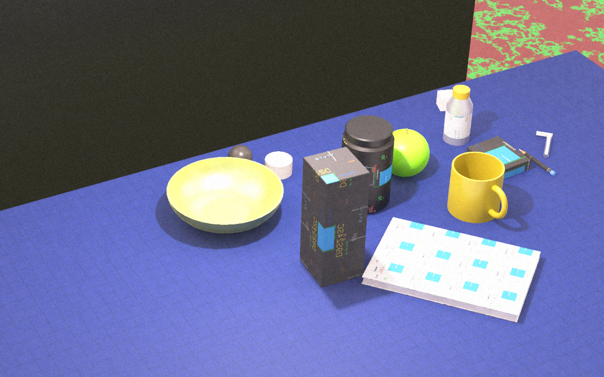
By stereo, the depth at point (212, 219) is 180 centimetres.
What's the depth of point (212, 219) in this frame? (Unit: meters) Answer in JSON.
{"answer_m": 1.8}
